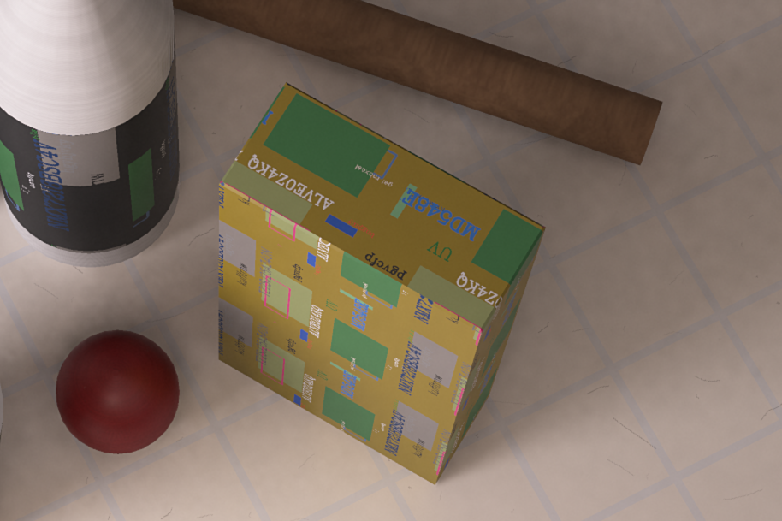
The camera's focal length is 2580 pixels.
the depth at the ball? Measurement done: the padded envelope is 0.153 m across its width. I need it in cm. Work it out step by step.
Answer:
Actual size ≈ 4.3 cm
Edge pixels: (73, 435), (160, 348)
Apparent size = √((160 − 73)² + (435 − 348)²) = 123 px
Distance = focal length × actual size / apparent size = 2580 × 4.3 / 123 = 90.2 cm
